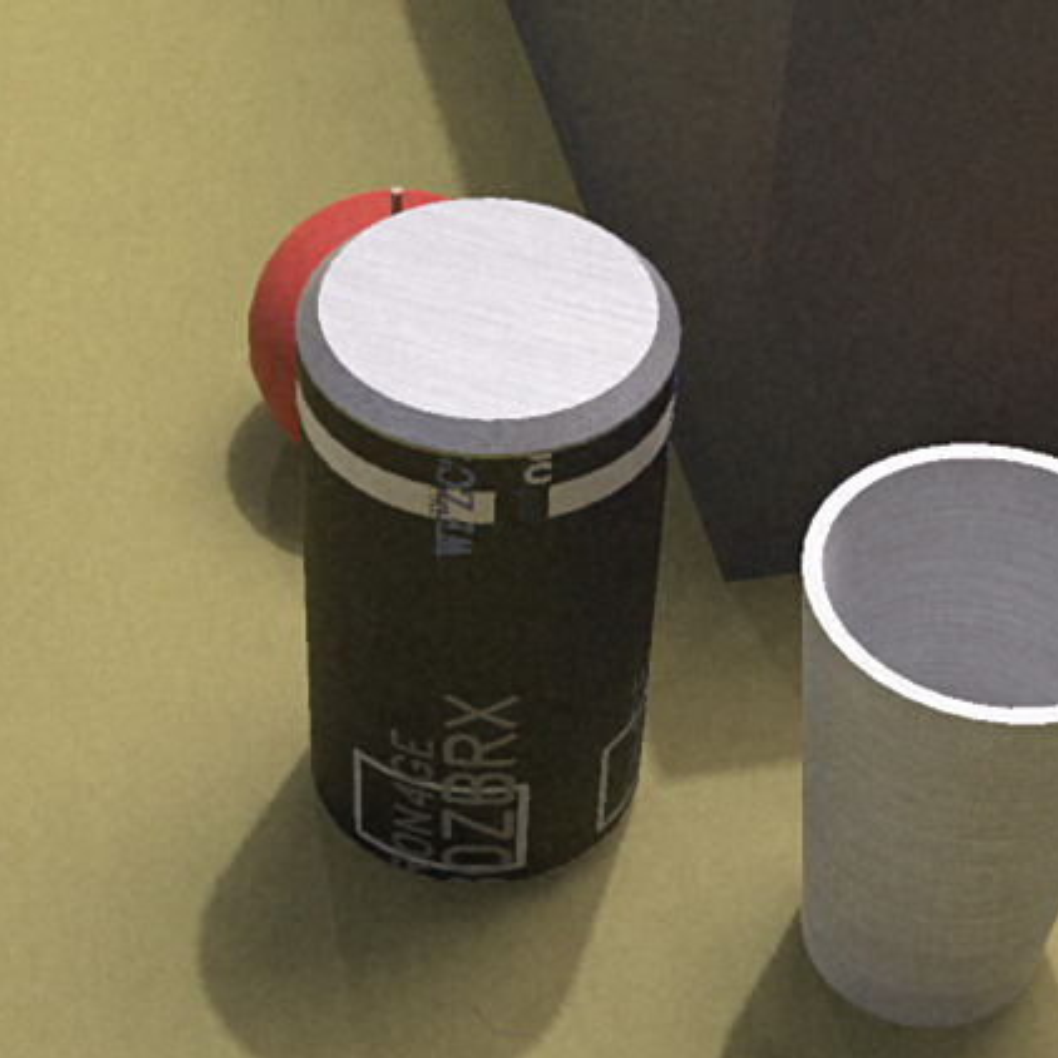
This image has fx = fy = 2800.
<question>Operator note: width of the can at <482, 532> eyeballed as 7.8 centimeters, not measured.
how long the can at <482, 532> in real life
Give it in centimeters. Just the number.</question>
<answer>13.2</answer>
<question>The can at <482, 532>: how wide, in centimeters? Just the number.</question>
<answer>6.3</answer>
